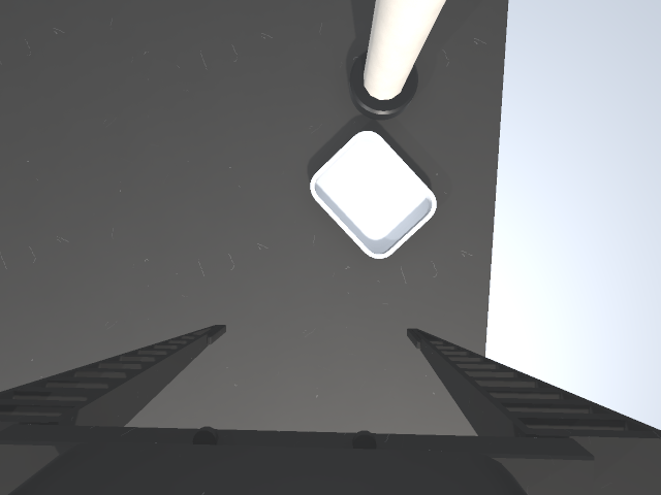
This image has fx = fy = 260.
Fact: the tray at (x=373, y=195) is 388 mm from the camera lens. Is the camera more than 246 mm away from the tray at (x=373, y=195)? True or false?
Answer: true
